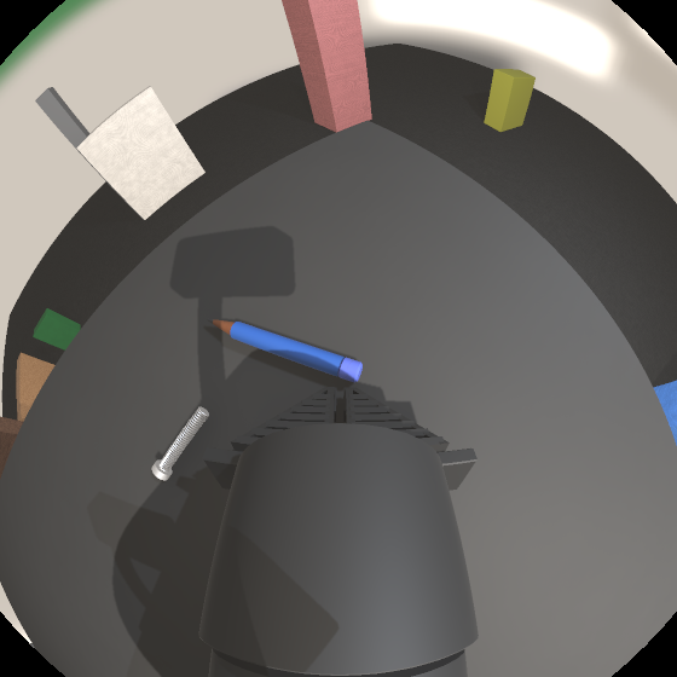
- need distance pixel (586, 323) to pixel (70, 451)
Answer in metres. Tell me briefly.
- That's roughly 0.429 m.
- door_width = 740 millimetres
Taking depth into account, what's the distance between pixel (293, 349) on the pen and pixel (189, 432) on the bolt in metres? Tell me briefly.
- roughly 0.077 m
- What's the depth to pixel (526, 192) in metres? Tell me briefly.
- That's 1.265 m.
